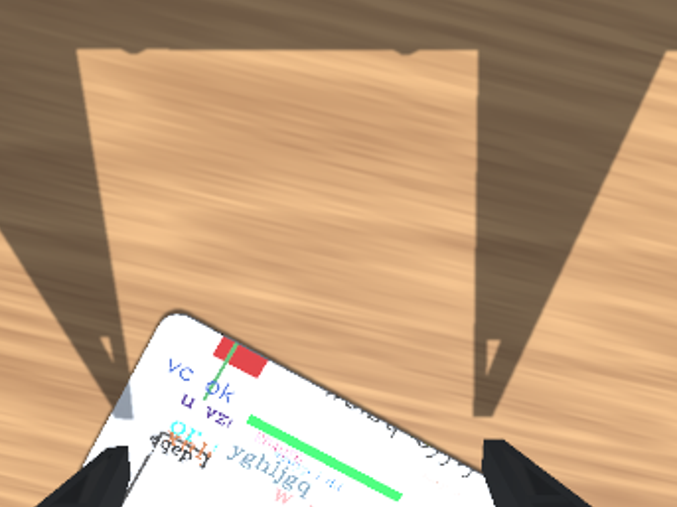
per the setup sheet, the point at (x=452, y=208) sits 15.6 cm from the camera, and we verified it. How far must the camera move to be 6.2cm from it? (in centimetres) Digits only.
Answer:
9.4
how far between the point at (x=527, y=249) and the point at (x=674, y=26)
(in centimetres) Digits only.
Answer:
4.4
